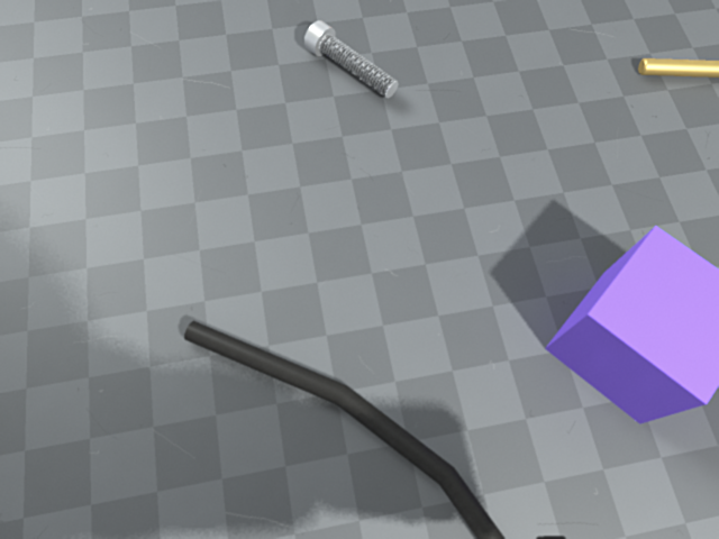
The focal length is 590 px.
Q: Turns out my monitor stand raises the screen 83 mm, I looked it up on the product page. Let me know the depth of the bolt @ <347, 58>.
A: 234 mm
